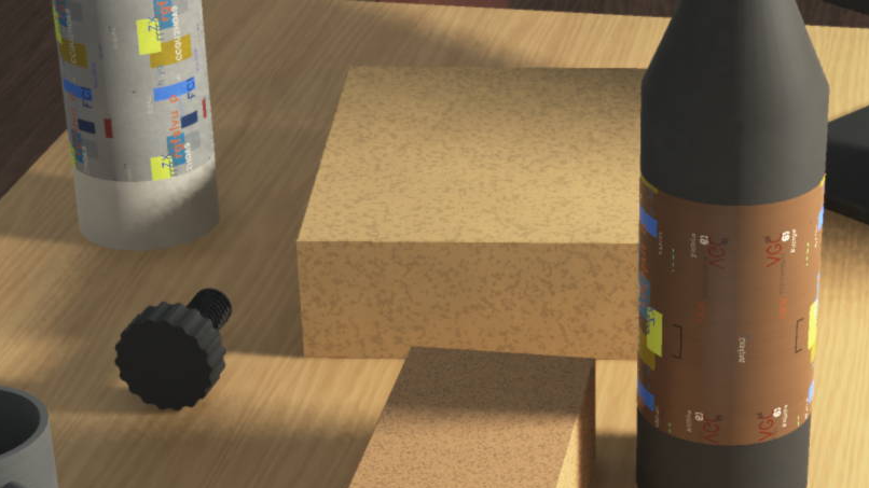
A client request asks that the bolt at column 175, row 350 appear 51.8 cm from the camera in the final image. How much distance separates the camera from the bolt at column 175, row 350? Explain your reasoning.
True size: about 5.1 cm
Edges: (119, 371), (220, 340)
Apparent size = sqrt((220 - 119)^2 + (371 - 340)^2) = 106 px
Focal length: about 2220 px
Distance from the camera = focal length * true size / apparent size = 2220 * 5.1 / 106 = 106.8 cm
